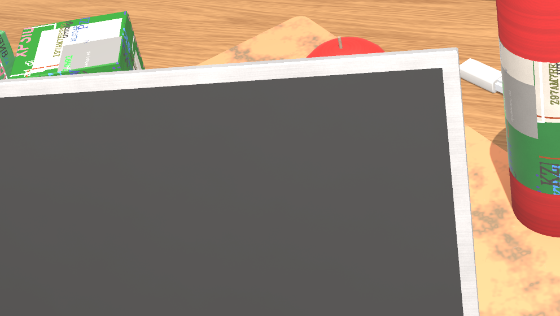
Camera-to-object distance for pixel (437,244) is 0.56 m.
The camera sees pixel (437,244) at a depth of 0.56 m.
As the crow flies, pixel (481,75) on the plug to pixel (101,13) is 0.343 m.
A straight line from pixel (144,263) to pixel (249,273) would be 0.054 m long.
